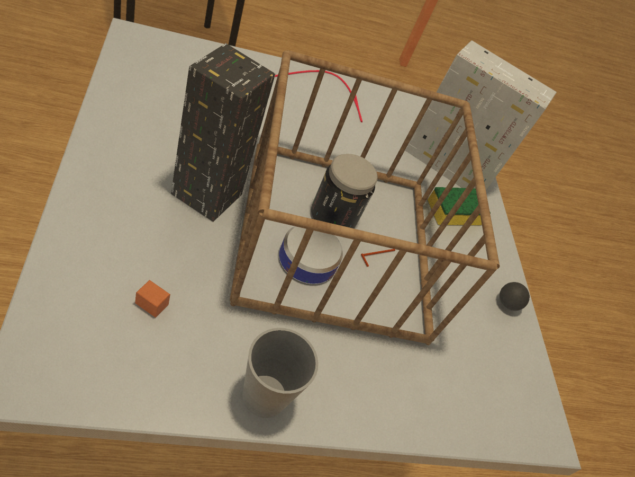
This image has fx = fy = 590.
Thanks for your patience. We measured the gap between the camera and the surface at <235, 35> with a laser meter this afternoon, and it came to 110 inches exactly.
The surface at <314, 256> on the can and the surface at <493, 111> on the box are 18.6 inches apart.
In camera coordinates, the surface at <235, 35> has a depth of 110 inches.
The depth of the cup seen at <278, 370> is 34.2 inches.
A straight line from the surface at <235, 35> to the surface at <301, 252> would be 87.6 inches long.
